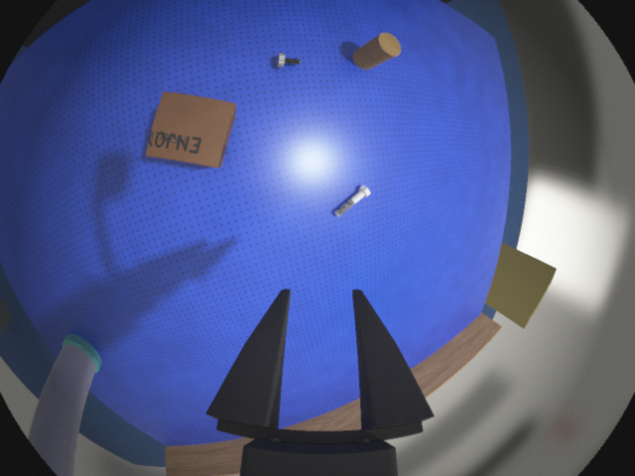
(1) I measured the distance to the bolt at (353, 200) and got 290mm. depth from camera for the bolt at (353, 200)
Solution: 290mm
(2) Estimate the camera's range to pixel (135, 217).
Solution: 201mm
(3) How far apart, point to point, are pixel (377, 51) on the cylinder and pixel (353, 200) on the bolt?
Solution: 202mm
